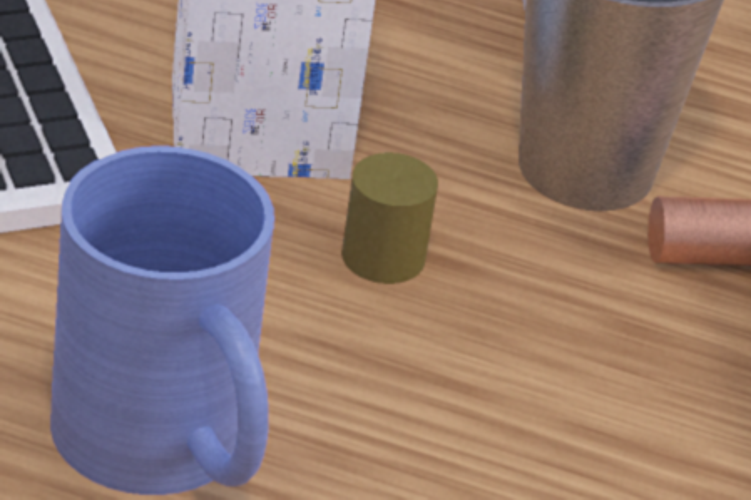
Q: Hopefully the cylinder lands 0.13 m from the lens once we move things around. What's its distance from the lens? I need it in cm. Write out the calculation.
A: True size ~ 5.0 cm
Edge pixels: (378, 281), (399, 154)
Apparent size = sqrt((399 - 378)**2 + (281 - 154)**2) = 129 px
Focal length ~ 2400 px
Depth = focal length * true size / apparent size = 2400 * 5.0 / 129 = 93.0 cm
